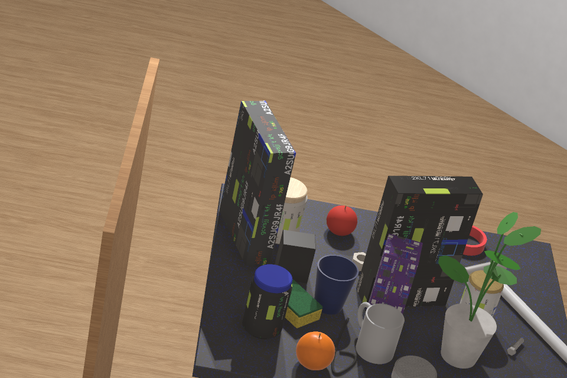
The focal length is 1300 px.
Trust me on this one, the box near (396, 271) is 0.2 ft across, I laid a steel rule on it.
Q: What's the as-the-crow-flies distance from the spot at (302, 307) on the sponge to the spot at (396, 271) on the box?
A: It comes to 0.6 ft.
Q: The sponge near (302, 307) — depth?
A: 7.4 ft from the camera.
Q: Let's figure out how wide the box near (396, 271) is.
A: 0.2 ft
